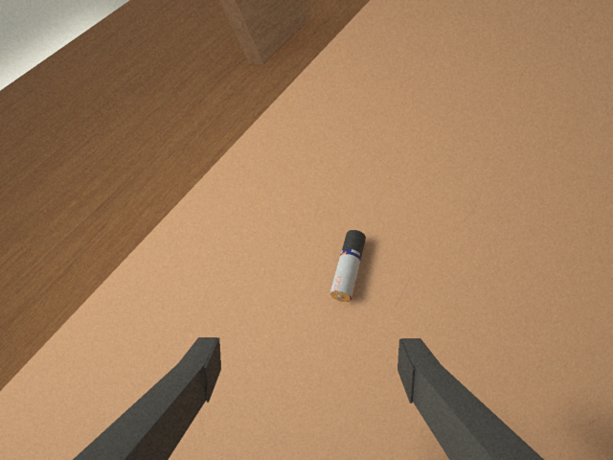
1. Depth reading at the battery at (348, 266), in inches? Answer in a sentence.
The depth of the battery at (348, 266) is 10.1 inches.
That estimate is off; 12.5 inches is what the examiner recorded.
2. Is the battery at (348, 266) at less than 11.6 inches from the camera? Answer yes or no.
no
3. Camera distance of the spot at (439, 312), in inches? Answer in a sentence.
Seen from the camera, the spot at (439, 312) lies at a depth of 11.2 inches.
